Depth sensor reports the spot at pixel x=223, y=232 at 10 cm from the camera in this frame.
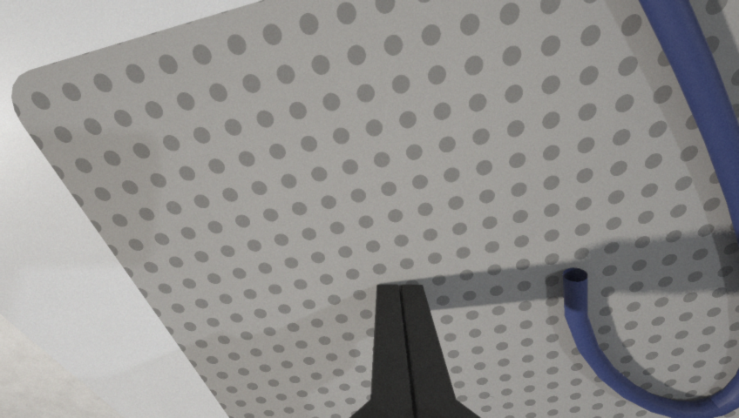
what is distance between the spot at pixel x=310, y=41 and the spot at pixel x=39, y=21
Around 6 cm
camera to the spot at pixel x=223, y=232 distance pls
10 cm
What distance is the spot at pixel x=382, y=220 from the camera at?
Around 10 cm
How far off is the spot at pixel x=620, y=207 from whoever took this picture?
Around 10 cm
